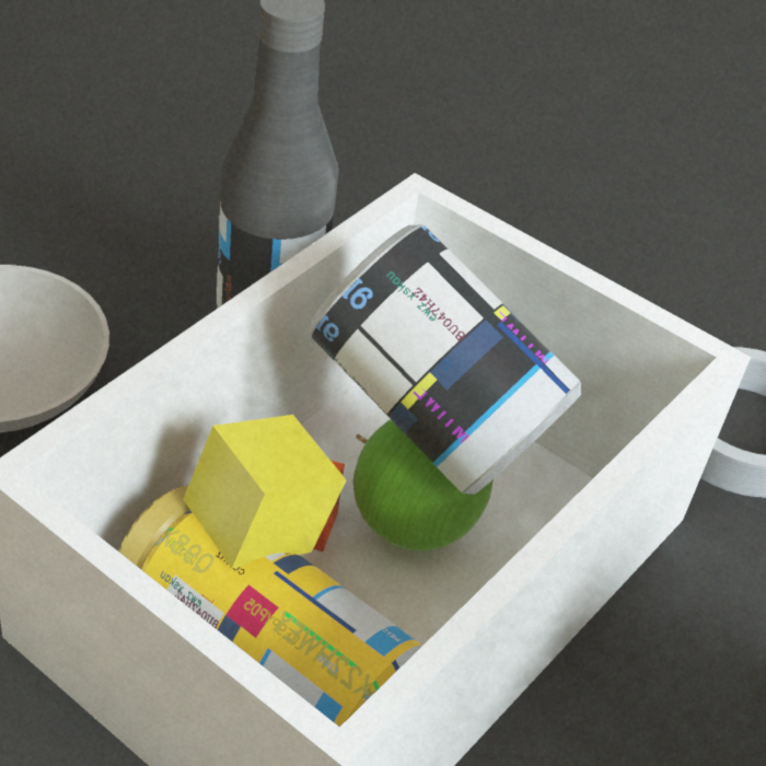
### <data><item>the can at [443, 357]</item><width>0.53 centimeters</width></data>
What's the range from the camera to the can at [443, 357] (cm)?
approx. 61.9 centimeters

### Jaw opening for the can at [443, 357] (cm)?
Roughly 7.2 centimeters. The 0.53 centimeters figure must have the wrong number or unit.

